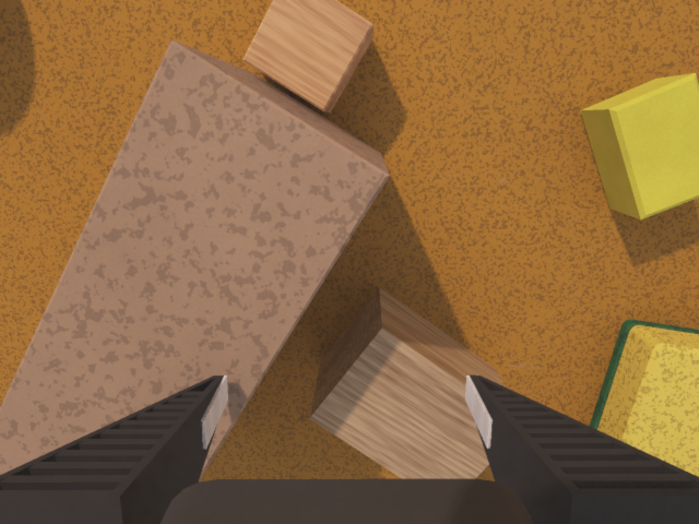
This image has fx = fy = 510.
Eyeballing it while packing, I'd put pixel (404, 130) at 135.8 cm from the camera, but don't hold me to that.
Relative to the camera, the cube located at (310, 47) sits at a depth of 16.9 cm.
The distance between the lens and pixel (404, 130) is 20.6 cm.
